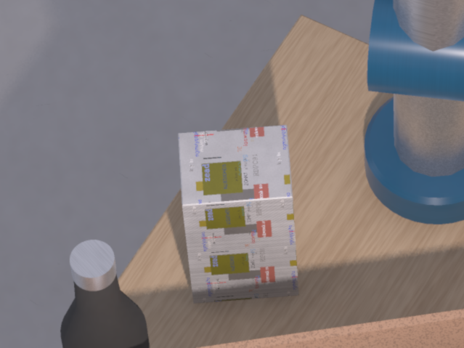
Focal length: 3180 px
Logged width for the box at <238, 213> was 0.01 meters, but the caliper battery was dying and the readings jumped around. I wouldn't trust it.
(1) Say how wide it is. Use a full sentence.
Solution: The width across the box at <238, 213> works out to 0.08 meters.
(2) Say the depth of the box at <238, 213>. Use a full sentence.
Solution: The camera is separated from the box at <238, 213> by 2.28 meters.
